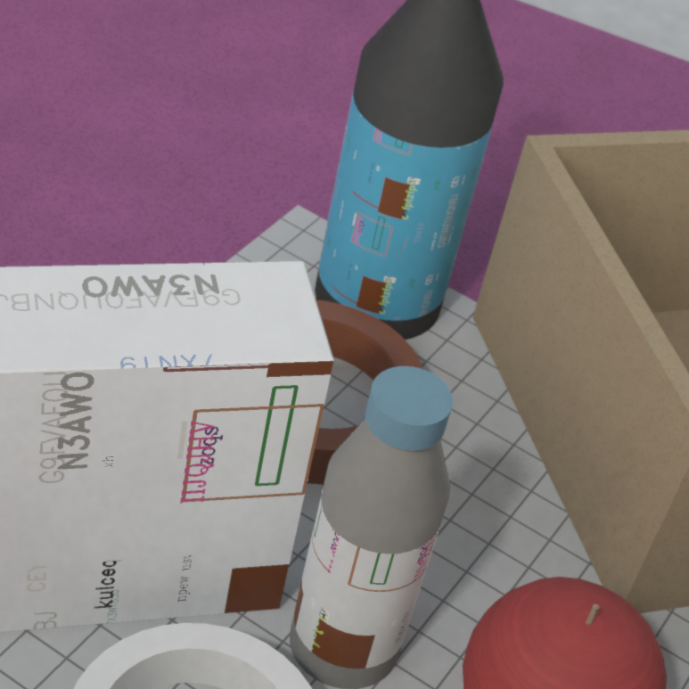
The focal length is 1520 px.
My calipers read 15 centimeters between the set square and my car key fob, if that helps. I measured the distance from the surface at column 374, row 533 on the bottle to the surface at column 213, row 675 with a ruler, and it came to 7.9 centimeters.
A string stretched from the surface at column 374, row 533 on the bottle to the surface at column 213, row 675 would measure 7.9 centimeters.
